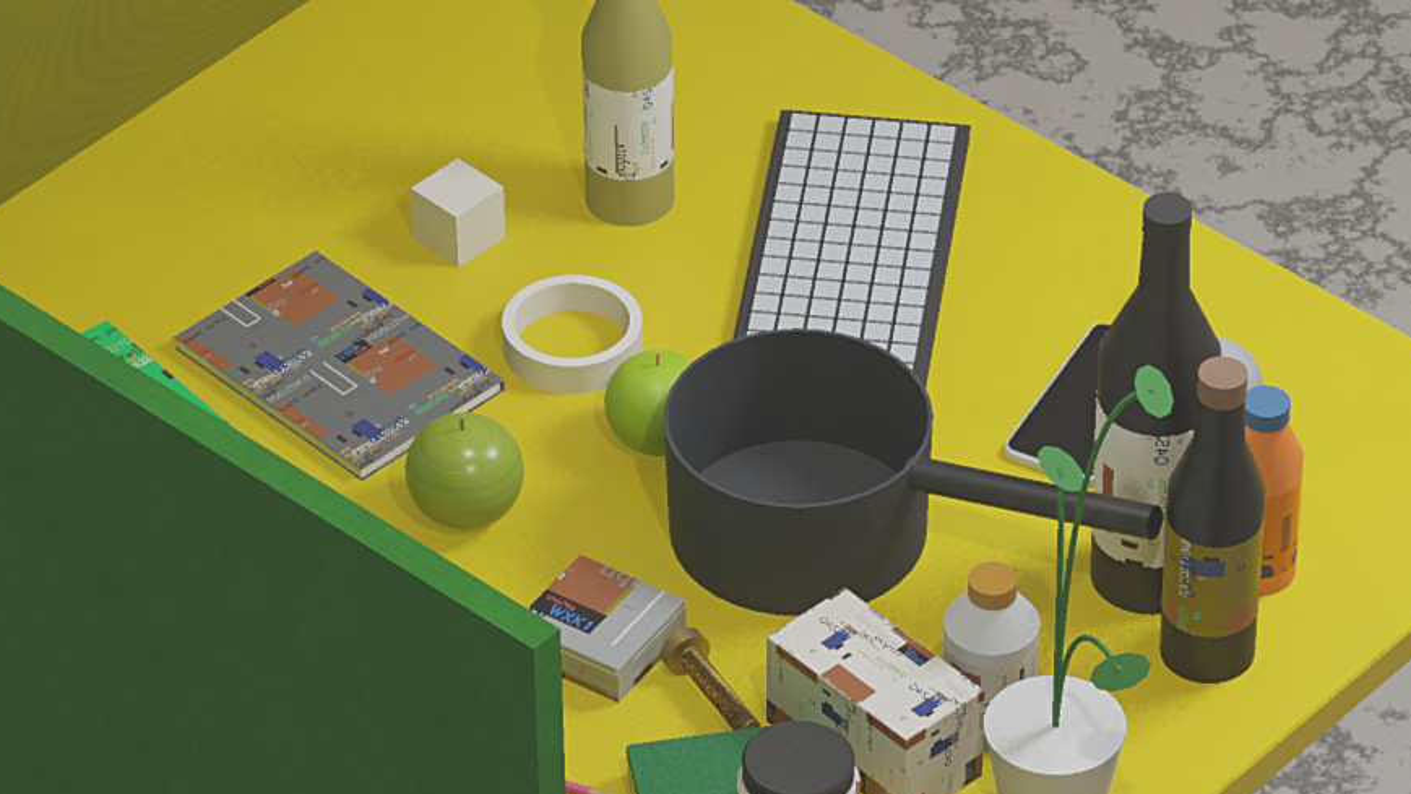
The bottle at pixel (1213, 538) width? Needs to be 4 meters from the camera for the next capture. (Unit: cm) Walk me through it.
Depth ≈ 417.2 cm
Endpoints: (1166, 517), (1261, 523)
Apparent size = √((1261 − 1166)² + (523 − 517)²) = 95 px
Focal length ≈ 6820 px
True size = depth × apparent size / focal length = 417.2 × 95 / 6820 = 5.8 cm
